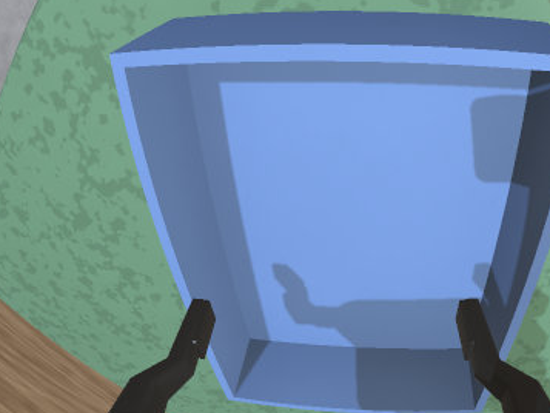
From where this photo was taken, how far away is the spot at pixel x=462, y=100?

Roughly 0.143 metres from the viewpoint.

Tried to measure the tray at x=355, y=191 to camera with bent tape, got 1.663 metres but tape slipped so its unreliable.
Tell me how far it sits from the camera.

It's 0.178 metres away.

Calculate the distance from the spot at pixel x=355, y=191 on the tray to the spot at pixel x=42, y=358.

0.529 metres

